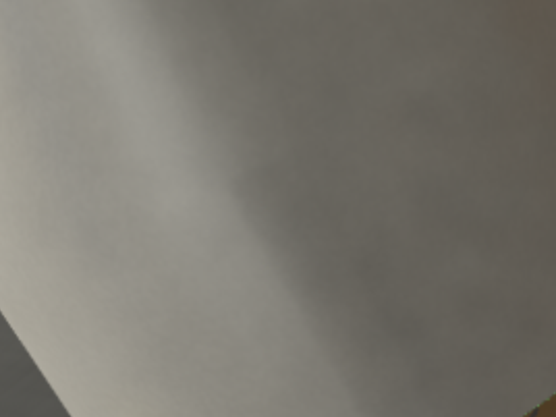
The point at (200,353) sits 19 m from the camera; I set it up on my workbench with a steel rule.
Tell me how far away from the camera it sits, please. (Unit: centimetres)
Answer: 19 m can't be right. It looks like about 19 cm.
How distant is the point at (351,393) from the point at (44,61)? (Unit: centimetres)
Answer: Approximately 4.2 cm.
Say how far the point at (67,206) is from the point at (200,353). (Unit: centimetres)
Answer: Roughly 1.9 cm in a straight line.
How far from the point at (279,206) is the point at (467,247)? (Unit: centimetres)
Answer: The distance is about 1.9 cm.
